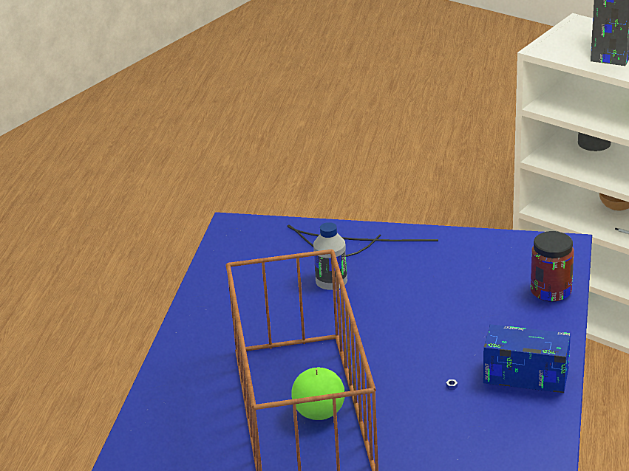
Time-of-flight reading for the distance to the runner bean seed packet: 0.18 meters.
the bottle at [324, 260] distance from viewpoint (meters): 2.47
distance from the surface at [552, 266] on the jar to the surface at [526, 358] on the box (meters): 0.24
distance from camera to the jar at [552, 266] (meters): 2.39
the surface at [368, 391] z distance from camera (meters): 1.98
